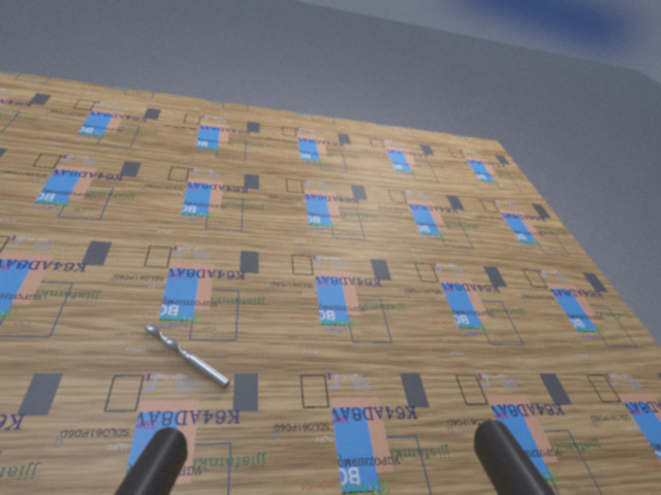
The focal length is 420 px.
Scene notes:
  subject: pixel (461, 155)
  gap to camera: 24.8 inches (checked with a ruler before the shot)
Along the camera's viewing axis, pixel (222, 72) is 70.5 inches out.
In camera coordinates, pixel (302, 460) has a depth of 10.5 inches.
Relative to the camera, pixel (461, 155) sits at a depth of 24.8 inches.
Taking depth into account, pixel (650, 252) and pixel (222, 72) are 69.8 inches apart.
